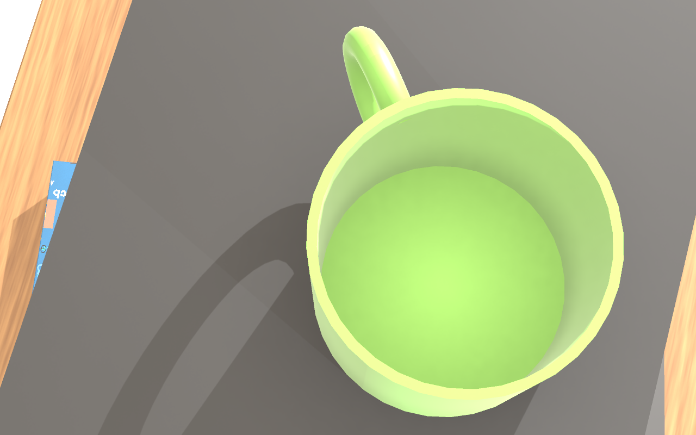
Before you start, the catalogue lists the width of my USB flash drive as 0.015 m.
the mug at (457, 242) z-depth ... 0.44 m
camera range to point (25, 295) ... 1.11 m
